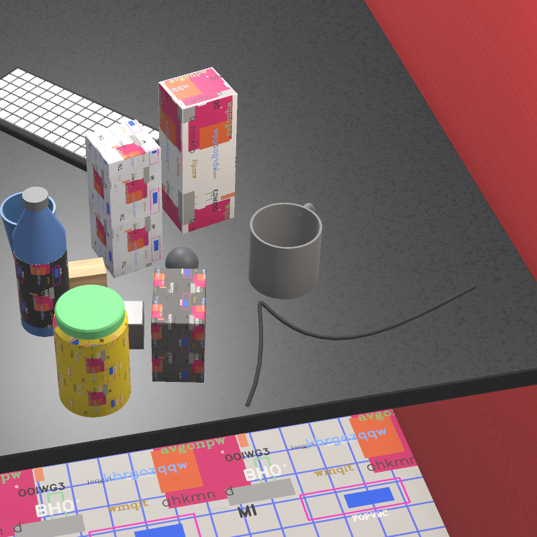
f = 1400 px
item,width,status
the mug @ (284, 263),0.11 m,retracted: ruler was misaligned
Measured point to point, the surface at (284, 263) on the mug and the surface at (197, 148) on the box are 0.19 m apart.
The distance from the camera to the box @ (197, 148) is 1.78 m.
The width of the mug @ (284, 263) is 0.09 m.
